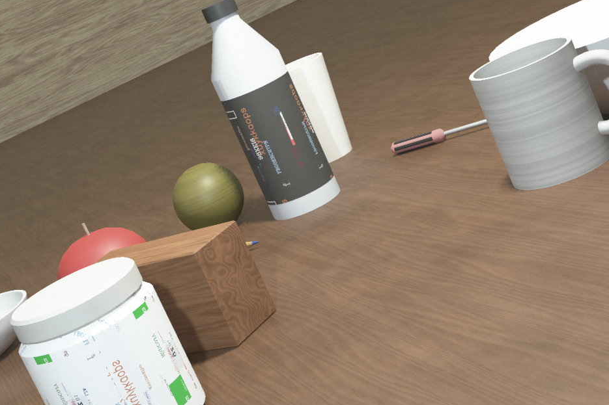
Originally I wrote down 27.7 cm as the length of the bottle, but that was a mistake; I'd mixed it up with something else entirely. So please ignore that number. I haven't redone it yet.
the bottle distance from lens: 97.1 cm.
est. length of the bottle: 19.8 cm.
